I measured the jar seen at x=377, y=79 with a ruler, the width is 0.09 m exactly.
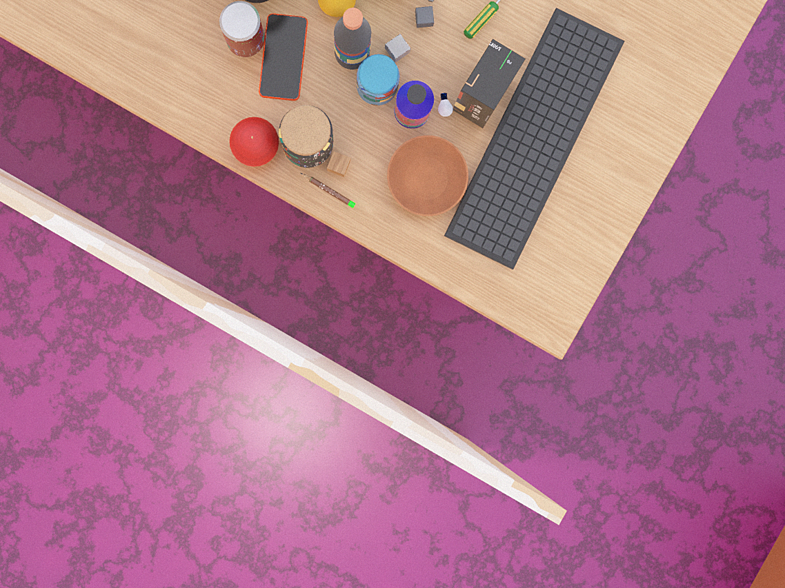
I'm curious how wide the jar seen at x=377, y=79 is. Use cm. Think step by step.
Actual size ≈ 9.0 cm (given)
So the width is 9.0 cm.
